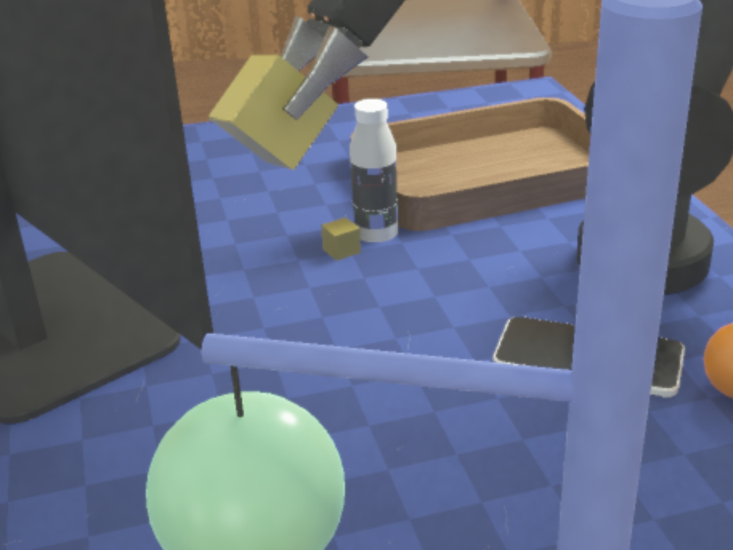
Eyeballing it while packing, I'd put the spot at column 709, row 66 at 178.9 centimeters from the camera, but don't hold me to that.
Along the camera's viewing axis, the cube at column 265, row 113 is 77.3 centimeters out.
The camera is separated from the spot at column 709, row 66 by 84.8 centimeters.
